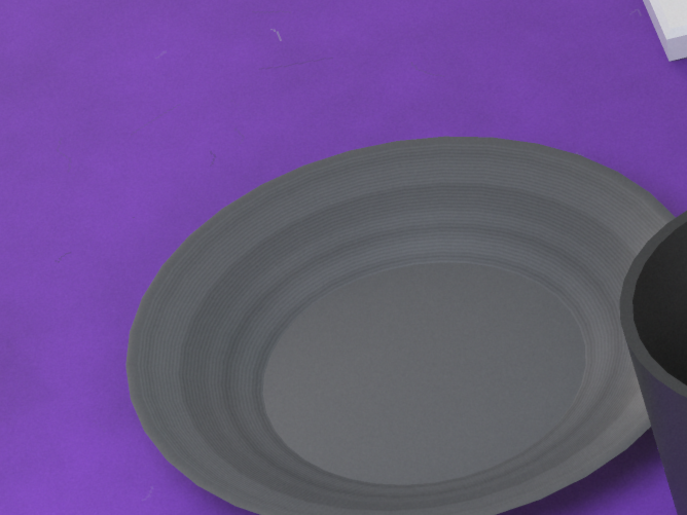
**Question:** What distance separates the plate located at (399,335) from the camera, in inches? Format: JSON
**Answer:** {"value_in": 40.3}

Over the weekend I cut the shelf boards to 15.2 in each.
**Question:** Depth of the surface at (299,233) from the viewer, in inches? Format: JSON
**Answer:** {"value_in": 41.2}

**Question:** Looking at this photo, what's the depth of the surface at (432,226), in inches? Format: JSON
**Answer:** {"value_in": 41.2}

